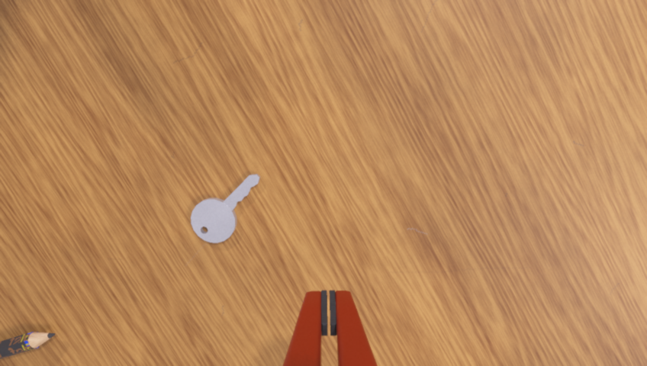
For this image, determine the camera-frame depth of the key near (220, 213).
0.239 m
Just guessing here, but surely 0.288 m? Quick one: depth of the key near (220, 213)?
0.239 m
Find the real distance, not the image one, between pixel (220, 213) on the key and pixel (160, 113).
0.059 m
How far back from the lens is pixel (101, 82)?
0.233 m
